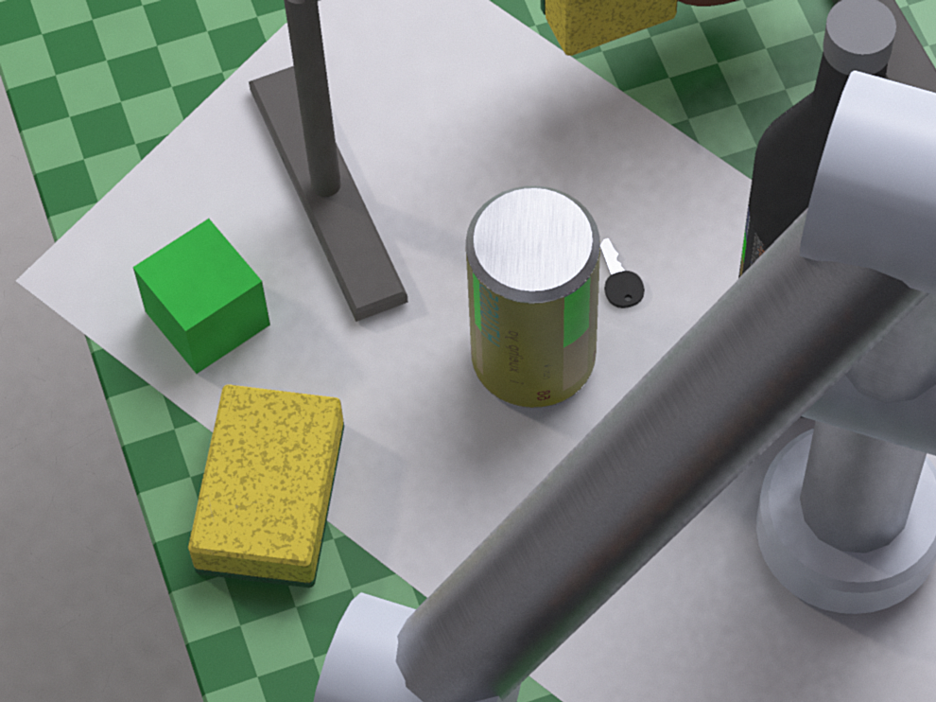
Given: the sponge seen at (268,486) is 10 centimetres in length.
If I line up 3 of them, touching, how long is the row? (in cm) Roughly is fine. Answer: 30
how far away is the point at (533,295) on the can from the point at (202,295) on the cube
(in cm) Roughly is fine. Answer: 19
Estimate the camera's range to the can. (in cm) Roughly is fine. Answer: 130
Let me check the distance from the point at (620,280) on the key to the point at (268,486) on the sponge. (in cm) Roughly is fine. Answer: 23
